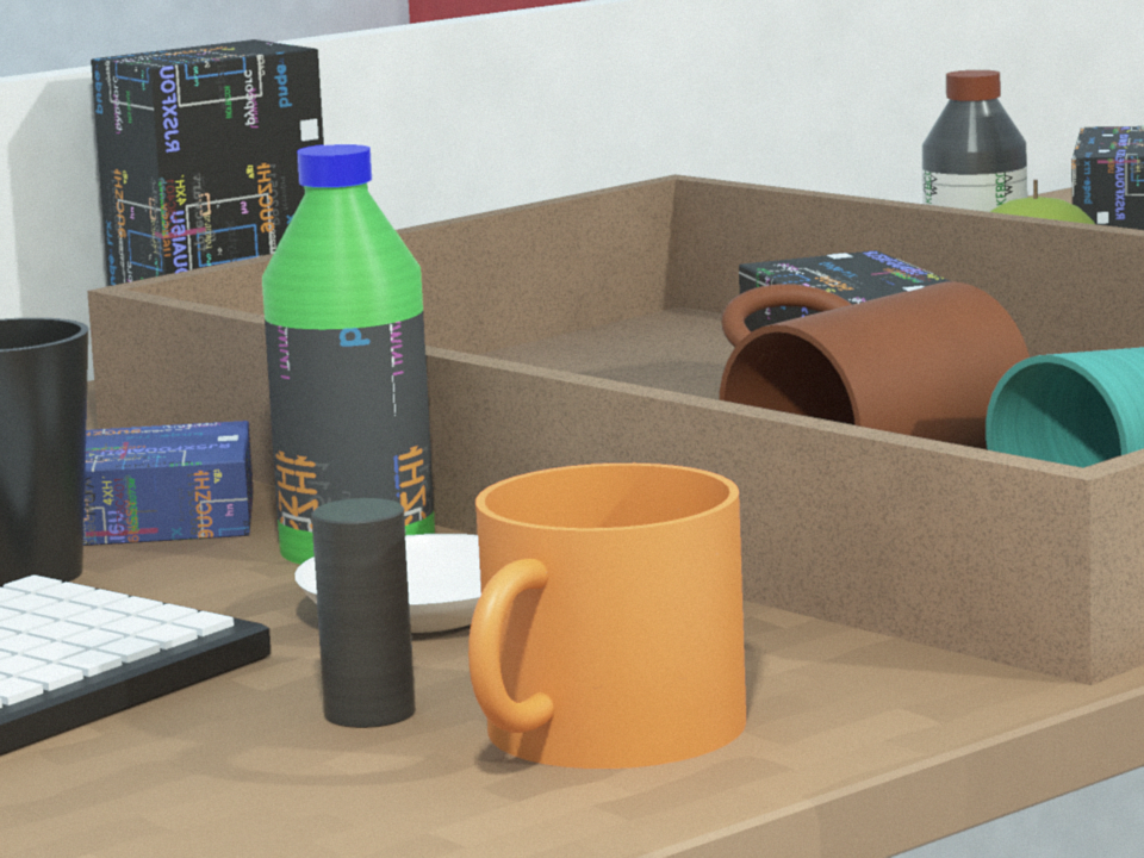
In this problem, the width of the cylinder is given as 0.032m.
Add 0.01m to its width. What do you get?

It works out to 0.042m.

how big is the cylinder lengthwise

It's 0.081m long.

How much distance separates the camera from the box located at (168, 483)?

That's 1.421m.

